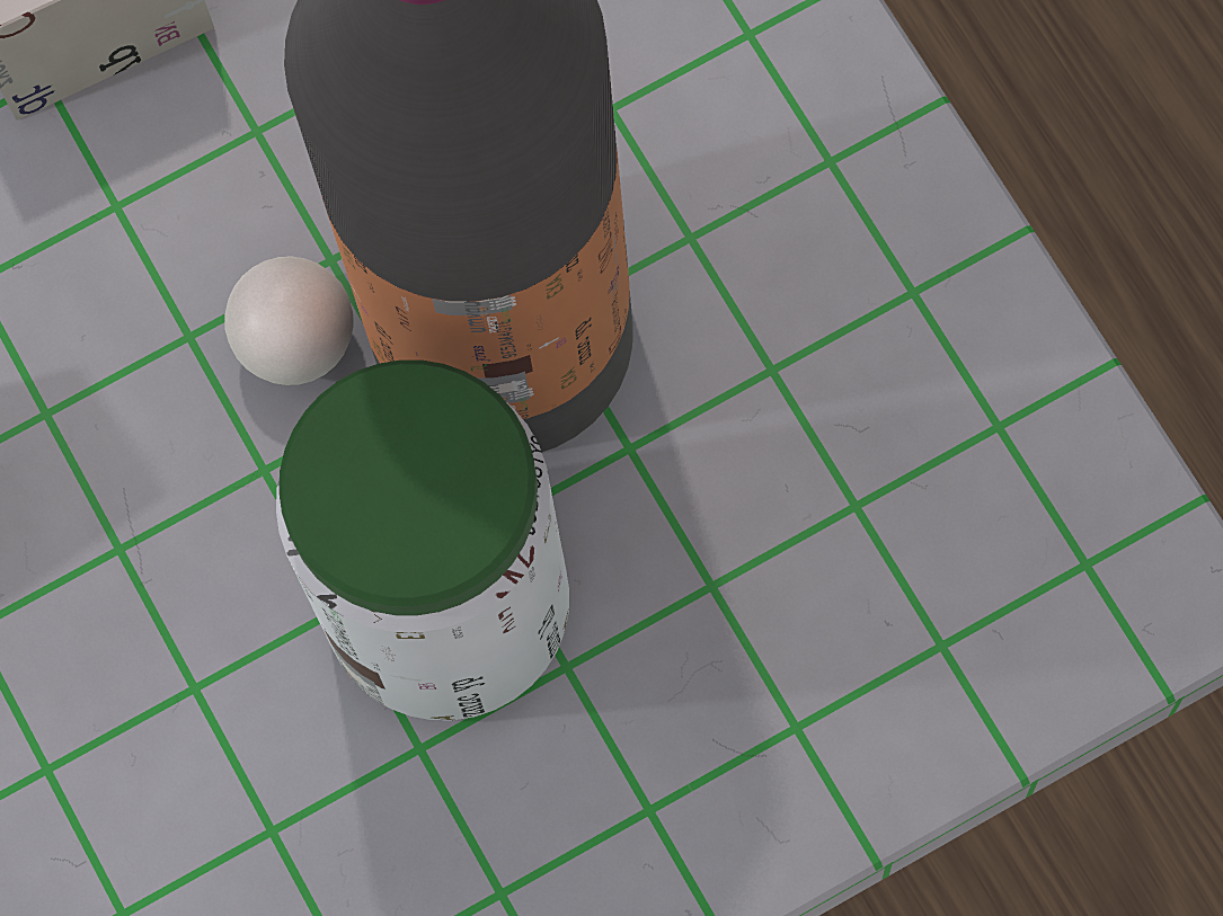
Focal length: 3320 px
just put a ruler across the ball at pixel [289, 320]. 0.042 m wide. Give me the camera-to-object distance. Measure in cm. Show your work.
Actual size ~ 4.2 cm (given)
Edges: (231, 292), (345, 349)
Size in the image = sqrt((345 - 231)**2 + (349 - 292)**2) = 127 px
Depth = focal length * actual size / size in the image = 3320 * 4.2 / 127 = 109.8 cm
